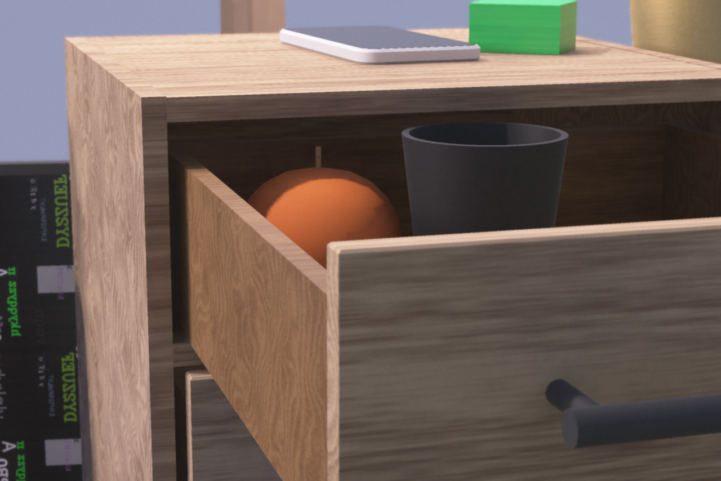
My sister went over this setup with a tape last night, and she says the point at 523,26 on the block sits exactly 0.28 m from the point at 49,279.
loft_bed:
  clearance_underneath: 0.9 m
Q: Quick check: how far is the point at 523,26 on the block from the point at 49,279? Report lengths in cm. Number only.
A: 28
